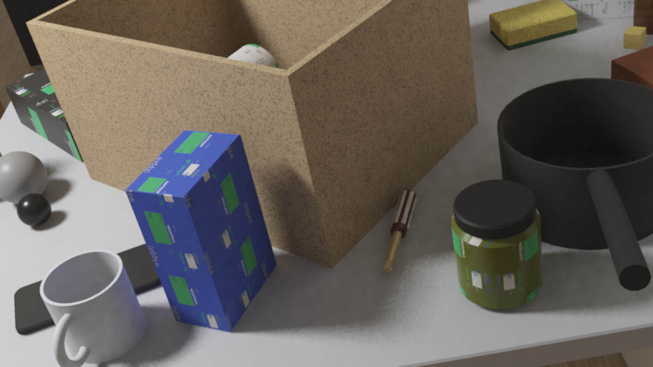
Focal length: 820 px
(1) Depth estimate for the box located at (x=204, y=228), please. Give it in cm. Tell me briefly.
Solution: Close to 71.6 cm.
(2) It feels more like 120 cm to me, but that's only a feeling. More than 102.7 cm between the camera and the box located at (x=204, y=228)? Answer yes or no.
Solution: No
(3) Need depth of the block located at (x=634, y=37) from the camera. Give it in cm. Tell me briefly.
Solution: Maybe 107.2 cm.
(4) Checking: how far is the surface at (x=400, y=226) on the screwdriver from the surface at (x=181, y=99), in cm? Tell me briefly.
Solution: My estimate is 25.6 cm.
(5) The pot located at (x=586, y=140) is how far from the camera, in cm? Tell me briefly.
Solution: It's 89.5 cm away.
